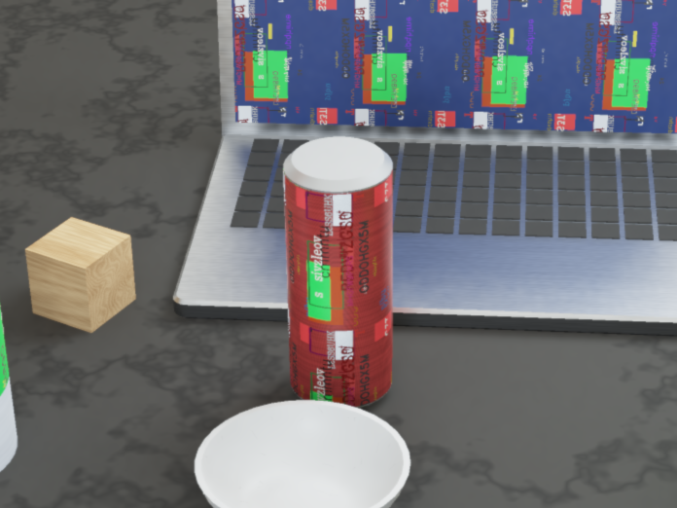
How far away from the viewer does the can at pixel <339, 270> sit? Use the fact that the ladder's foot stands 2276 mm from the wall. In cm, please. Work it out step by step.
True span ≈ 13.5 cm
Edge pixels: (338, 137), (338, 403)
Apparent span = 403 - 137 = 266 px
Focal length ≈ 1930 px
Depth = focal length × true span / apparent span = 1930 × 13.5 / 266 = 98.0 cm
